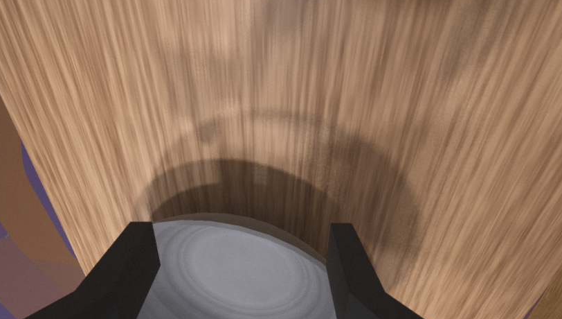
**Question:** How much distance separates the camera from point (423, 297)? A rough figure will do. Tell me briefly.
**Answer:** It's roughly 0.19 meters from the lens.

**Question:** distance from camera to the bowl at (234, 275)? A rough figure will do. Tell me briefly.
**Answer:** I'd estimate 0.21 meters.

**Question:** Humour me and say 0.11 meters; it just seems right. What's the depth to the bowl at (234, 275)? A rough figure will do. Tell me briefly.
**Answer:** It's about 0.21 meters away.

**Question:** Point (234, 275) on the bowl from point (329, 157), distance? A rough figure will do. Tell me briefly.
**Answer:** Close to 0.11 meters.

